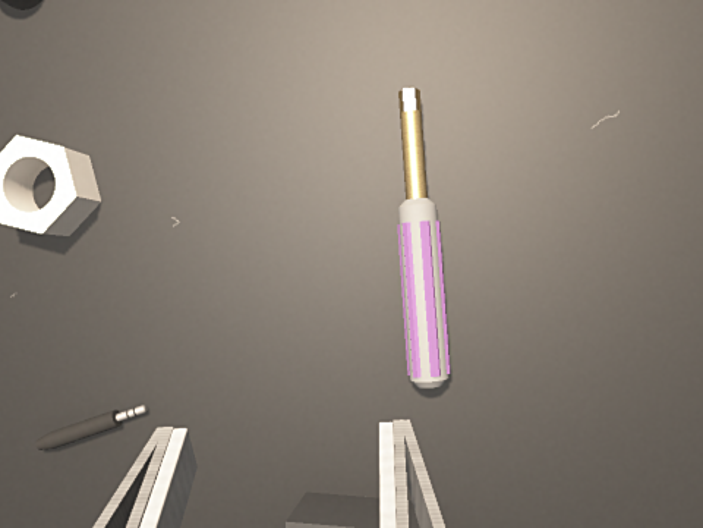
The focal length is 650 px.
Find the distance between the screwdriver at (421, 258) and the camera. 26.9 cm
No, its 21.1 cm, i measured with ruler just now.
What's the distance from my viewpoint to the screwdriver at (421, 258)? 21.1 cm
